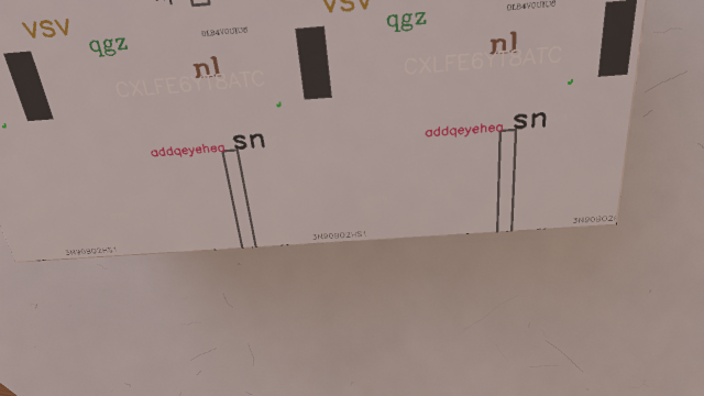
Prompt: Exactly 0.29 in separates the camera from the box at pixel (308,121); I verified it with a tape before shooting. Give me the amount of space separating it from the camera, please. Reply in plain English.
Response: About 5.6 in, going by the photo. Is 0.29 in a typo?

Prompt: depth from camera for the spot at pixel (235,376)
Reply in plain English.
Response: Roughly 10.5 in.

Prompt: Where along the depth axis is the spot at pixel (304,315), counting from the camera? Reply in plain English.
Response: About 9.8 in.

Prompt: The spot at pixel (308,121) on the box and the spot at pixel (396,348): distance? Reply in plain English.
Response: The distance is about 5.7 in.

